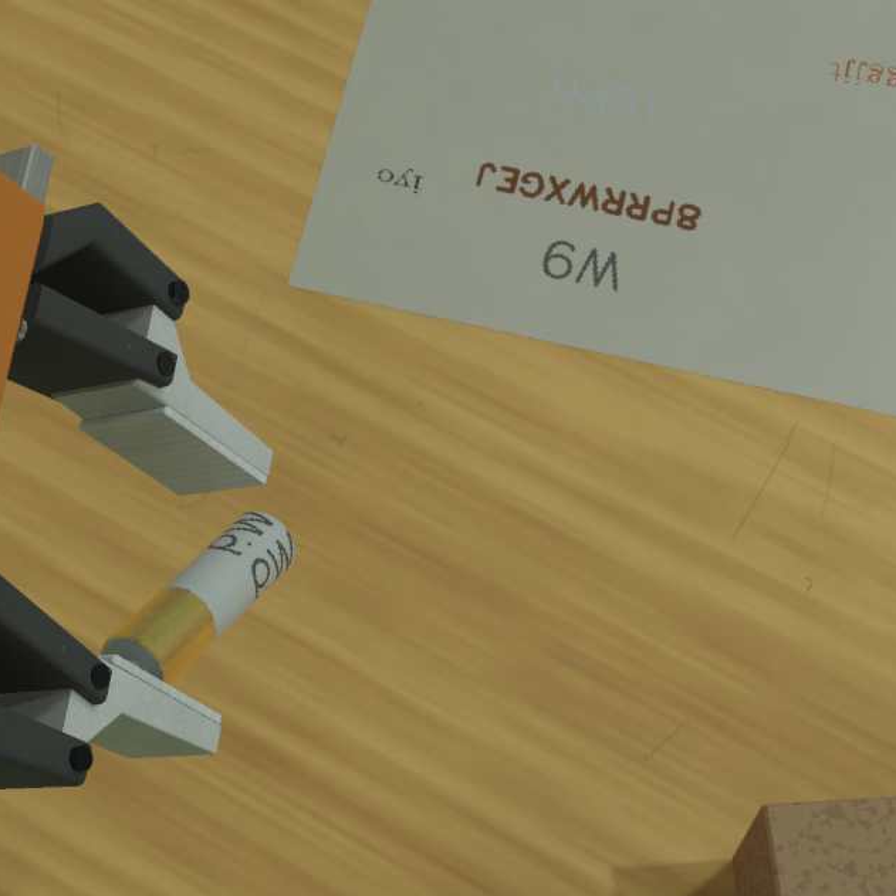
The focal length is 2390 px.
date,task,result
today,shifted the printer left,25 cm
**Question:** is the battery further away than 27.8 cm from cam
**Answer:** Yes.

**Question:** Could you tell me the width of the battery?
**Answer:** Around 1.4 cm.

